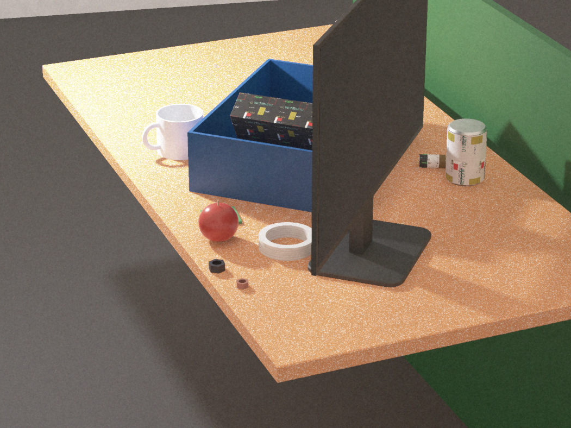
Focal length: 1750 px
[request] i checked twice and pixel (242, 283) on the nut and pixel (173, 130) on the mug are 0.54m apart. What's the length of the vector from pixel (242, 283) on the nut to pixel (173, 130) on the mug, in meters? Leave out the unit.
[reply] 0.54
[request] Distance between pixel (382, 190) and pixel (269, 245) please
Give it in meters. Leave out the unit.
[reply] 0.34
